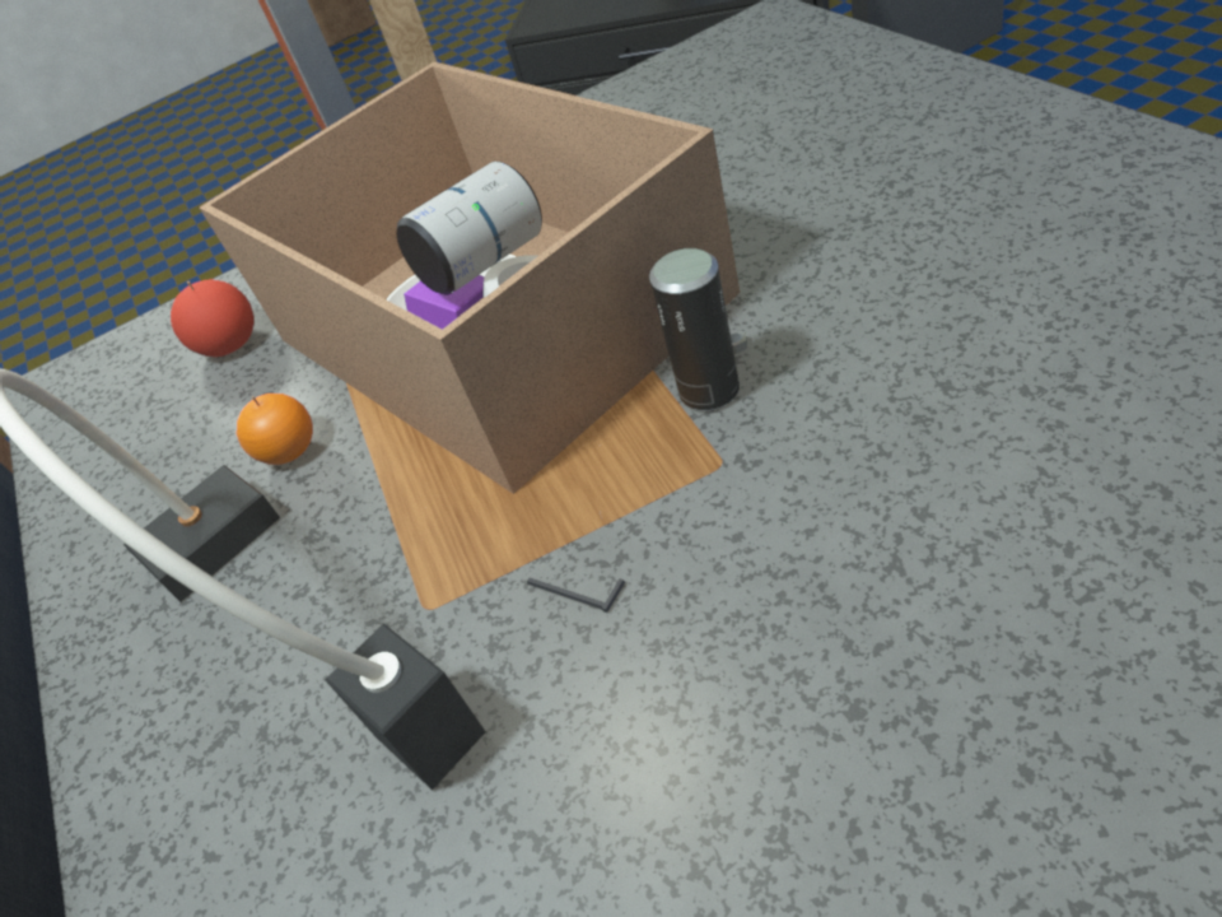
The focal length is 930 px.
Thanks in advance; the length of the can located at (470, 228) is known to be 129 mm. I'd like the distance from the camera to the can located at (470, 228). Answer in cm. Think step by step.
Physical size = 12.9 cm (your figure)
Edge pixels: (409, 267), (530, 186)
Size in pixels = √((530 - 409)² + (267 - 186)²) = 146 px
Distance = focal length × physical size / size in pixels = 930 × 12.9 / 146 = 82.2 cm
